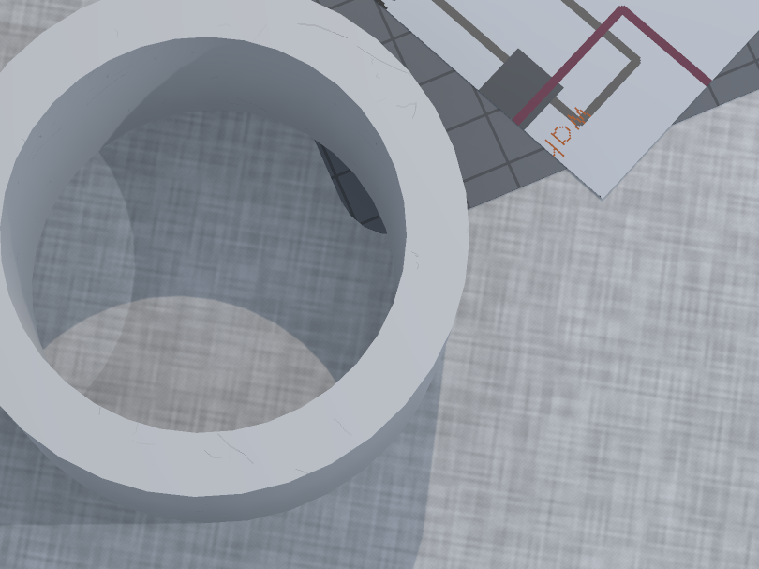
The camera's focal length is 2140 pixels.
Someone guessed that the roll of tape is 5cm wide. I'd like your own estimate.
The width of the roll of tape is 10cm.
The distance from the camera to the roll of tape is 43cm.
